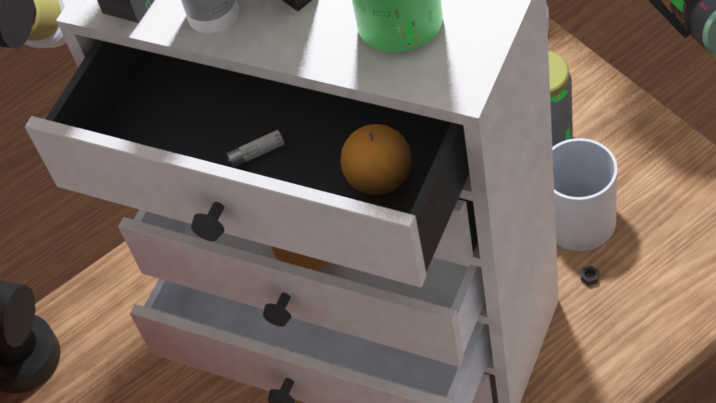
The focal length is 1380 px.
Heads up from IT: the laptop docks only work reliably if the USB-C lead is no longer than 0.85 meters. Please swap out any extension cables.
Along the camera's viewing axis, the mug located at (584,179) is 1.65 meters out.
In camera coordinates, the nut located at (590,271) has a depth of 1.6 meters.
